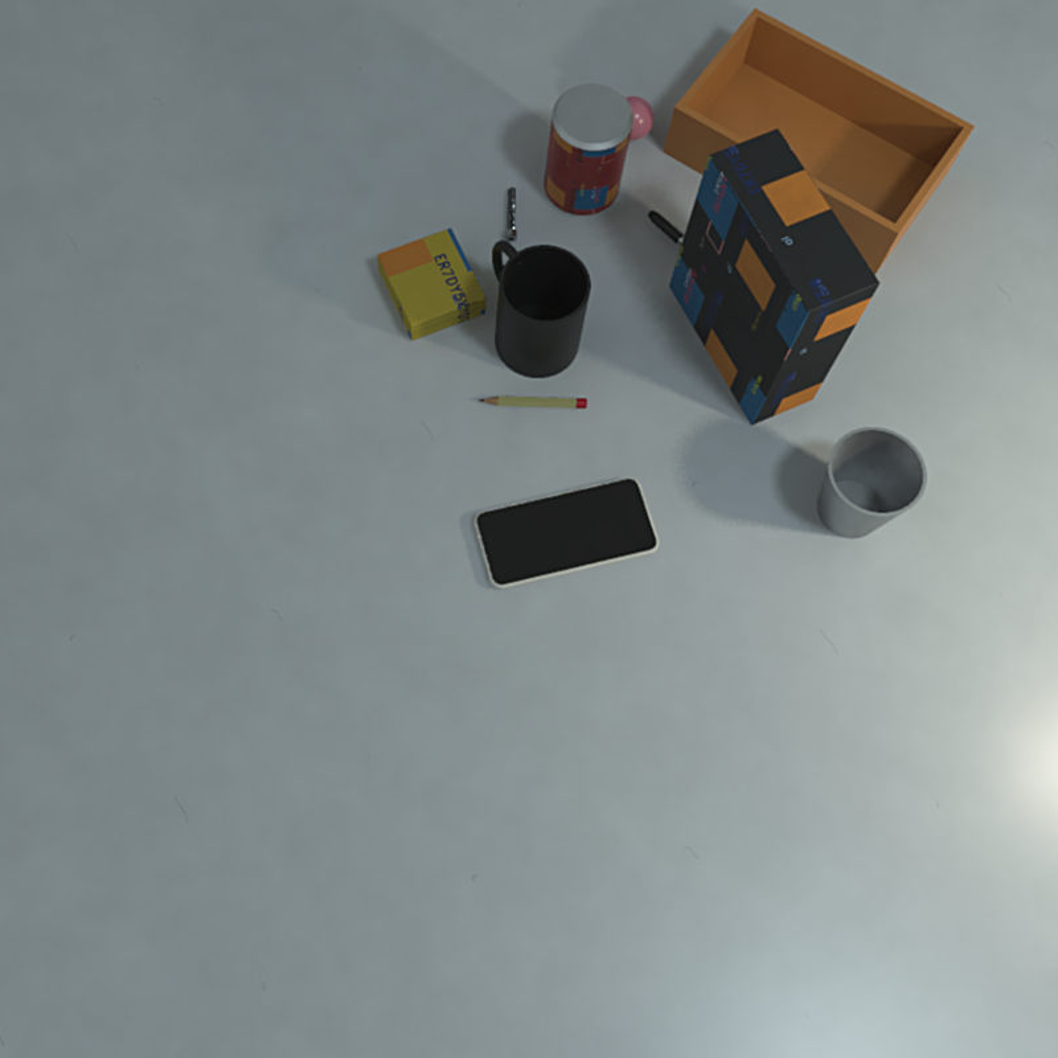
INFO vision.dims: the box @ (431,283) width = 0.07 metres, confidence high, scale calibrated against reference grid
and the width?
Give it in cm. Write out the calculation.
Physical size = 7.0 cm (given)
No estimate is needed, so the answer is 7.0 cm.
